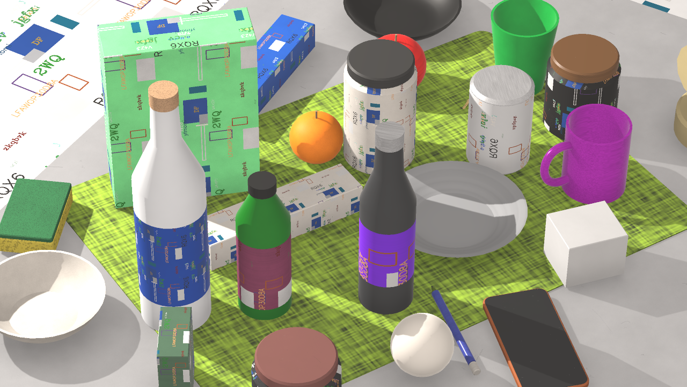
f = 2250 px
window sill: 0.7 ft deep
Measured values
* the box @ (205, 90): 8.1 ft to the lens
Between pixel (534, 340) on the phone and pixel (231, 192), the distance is 1.4 ft.
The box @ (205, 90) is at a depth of 8.1 ft.
